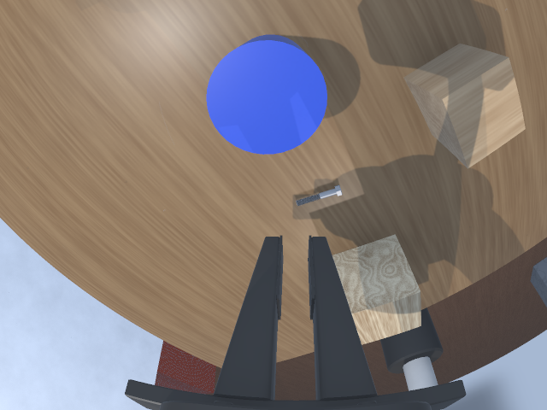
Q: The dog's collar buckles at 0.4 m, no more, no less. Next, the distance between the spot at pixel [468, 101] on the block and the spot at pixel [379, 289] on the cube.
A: 0.128 m
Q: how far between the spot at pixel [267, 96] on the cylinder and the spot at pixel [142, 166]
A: 0.112 m
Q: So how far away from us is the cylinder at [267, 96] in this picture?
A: 0.09 m
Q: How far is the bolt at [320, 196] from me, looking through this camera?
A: 0.174 m
